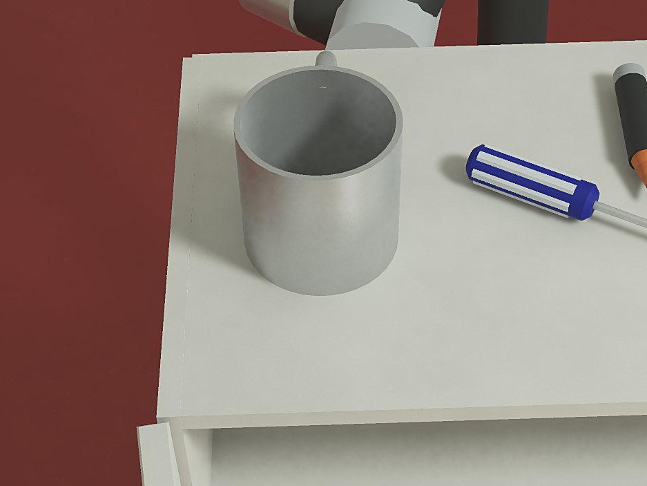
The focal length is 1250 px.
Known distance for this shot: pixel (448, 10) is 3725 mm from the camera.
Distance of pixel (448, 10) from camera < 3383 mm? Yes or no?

No

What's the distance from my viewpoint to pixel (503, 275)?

730 mm

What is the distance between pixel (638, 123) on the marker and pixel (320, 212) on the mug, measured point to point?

237 mm

